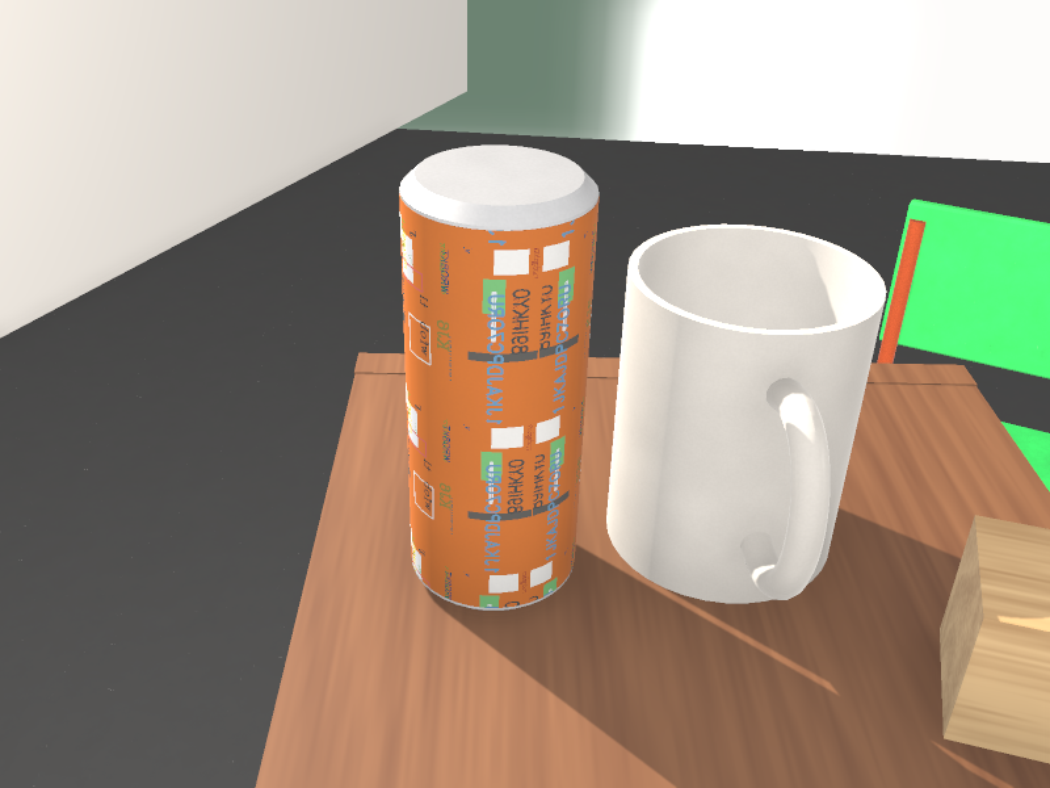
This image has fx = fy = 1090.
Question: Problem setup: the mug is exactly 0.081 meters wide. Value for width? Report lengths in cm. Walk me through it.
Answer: Real size = 8.1 cm (your figure)
So the width is 8.1 cm.
